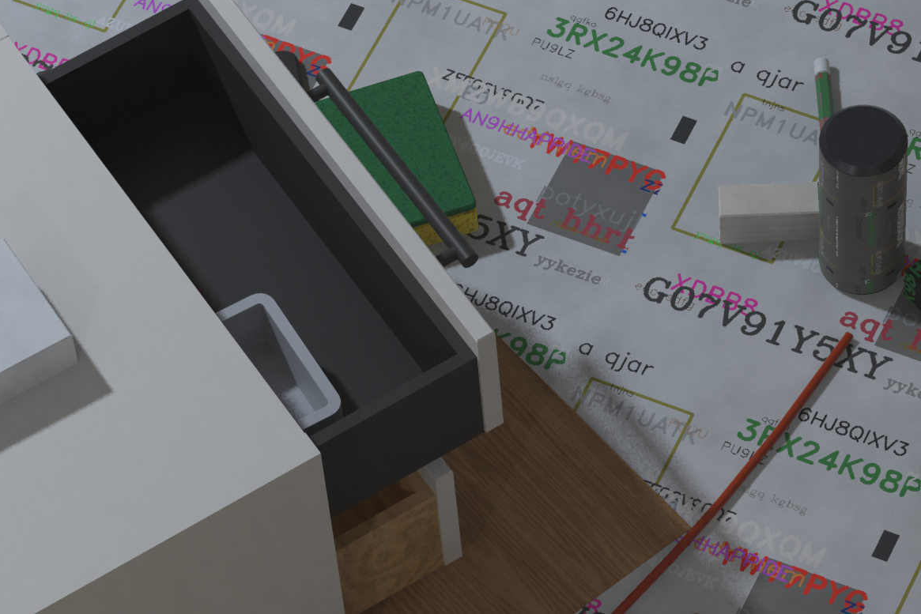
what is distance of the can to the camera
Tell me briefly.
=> 3.02 m, roughly.
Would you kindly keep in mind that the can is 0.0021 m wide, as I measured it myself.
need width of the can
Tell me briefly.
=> 0.0021 m can't be right. It looks like about 0.05 m.
